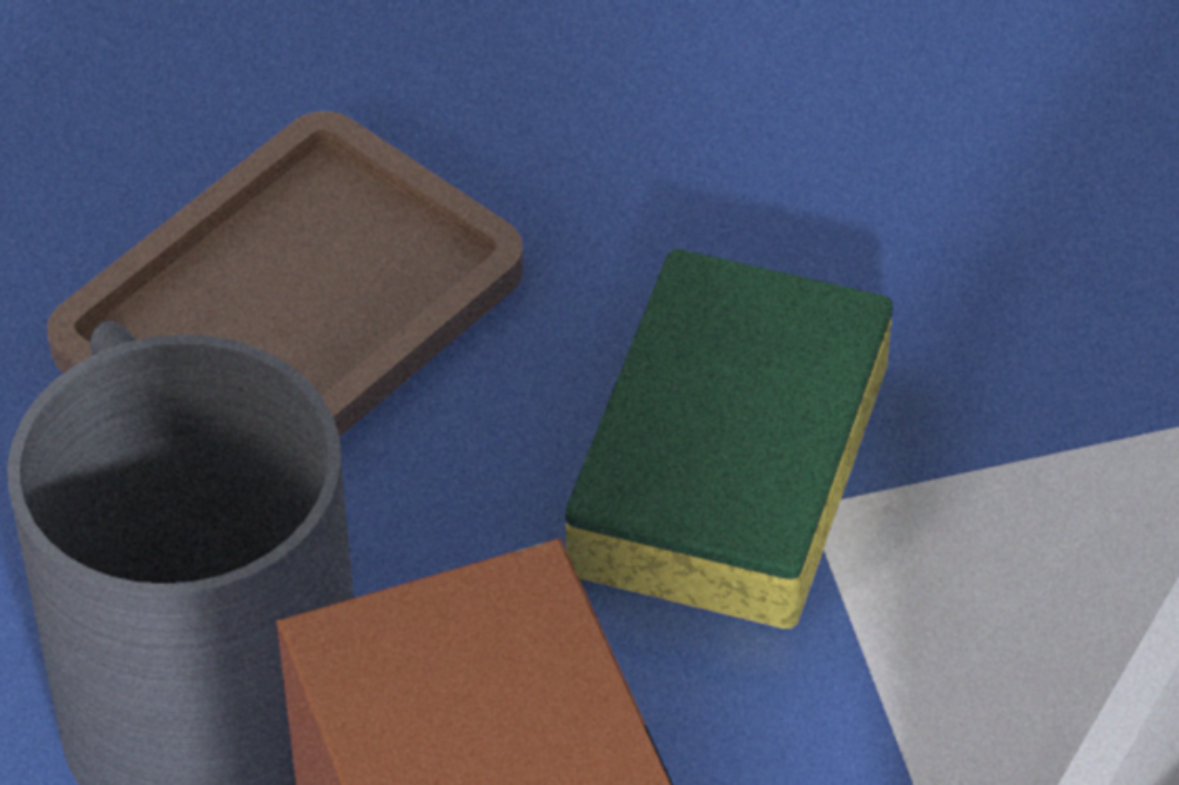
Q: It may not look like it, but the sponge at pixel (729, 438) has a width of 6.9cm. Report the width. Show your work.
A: Real size ~ 6.9 cm (as stated)
So the width is 6.9 cm.
